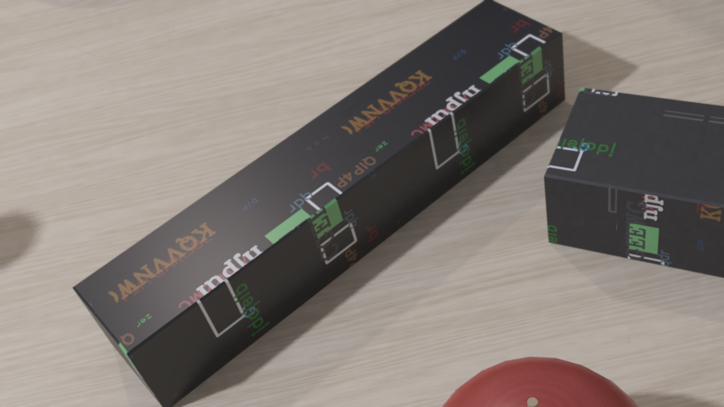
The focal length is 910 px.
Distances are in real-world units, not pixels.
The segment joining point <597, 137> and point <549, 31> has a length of 0.065 m.
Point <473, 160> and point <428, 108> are 0.034 m apart.
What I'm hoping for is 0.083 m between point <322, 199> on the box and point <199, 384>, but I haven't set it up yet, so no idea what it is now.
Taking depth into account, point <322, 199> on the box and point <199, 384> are 0.08 m apart.
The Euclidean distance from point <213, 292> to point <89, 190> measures 0.132 m.
